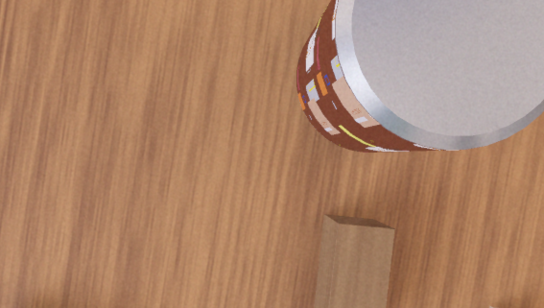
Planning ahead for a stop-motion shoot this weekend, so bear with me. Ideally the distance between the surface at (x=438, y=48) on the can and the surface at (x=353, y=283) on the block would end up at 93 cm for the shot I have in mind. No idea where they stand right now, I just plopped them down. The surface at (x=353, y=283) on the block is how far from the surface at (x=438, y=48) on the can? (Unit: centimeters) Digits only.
12
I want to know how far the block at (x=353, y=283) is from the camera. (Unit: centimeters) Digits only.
23
